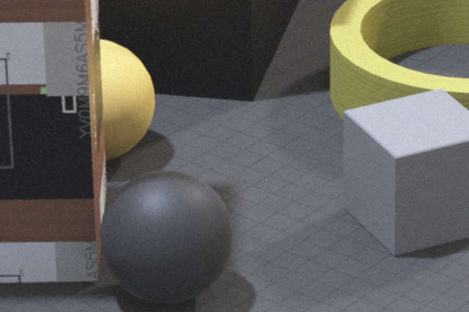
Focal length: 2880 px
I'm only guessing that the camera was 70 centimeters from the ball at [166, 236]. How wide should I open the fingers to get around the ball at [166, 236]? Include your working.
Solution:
Depth ≈ 85.0 cm
Endpoints: (100, 237), (231, 237)
Apparent size = 231 − 100 = 131 px
Actual size = depth × apparent size ÷ focal length = 85.0 × 131 ÷ 2880 = 3.9 cm
